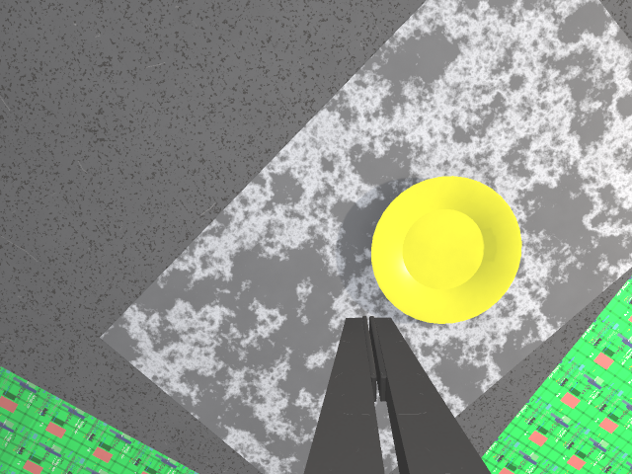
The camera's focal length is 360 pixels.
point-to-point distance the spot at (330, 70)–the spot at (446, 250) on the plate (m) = 0.22
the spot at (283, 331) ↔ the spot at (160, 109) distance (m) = 0.26
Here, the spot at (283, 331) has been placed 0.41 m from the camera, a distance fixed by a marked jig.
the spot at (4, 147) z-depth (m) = 0.4
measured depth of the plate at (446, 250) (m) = 0.38
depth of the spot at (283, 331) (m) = 0.41
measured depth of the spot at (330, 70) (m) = 0.36
